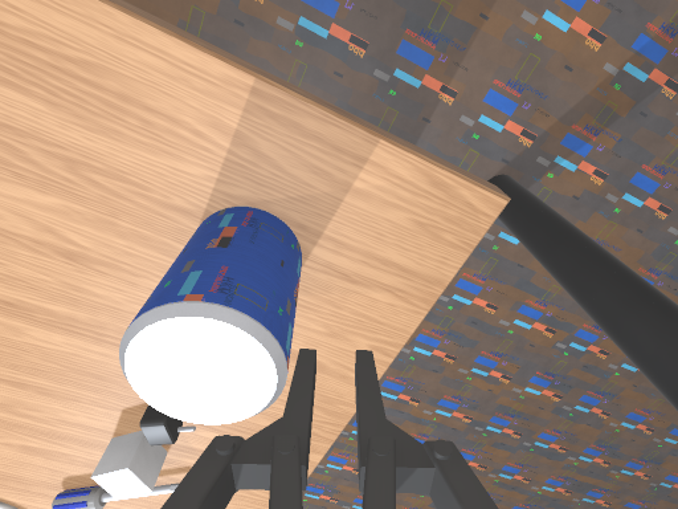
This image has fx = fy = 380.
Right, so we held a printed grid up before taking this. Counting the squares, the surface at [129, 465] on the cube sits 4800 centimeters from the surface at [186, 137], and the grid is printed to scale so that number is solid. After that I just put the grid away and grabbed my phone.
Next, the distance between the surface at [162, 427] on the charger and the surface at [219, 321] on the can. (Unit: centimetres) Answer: 22.3 centimeters.
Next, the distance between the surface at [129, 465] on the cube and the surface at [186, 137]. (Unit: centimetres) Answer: Roughly 27.9 centimeters. The 4800 centimeters figure must have the wrong number or unit.
